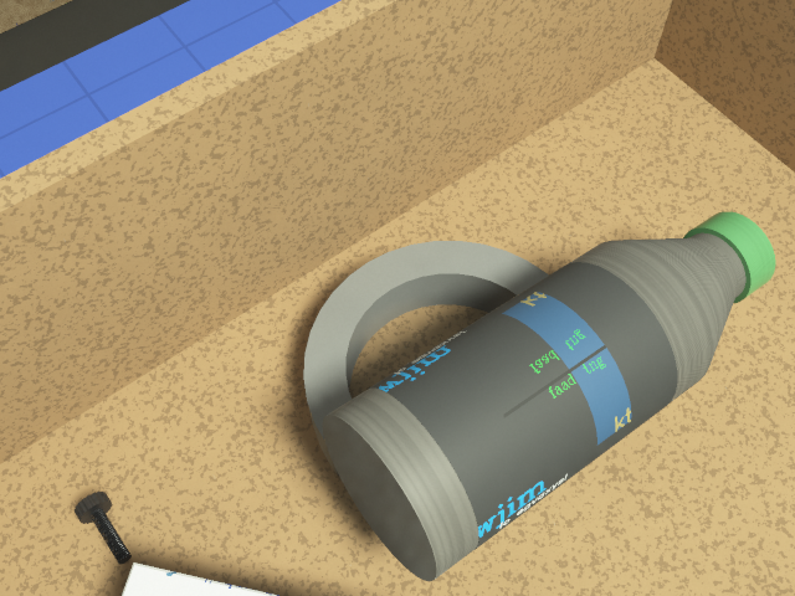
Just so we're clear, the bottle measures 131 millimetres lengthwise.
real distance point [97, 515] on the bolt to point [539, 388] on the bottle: 131 millimetres
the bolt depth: 250 millimetres
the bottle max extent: 131 millimetres
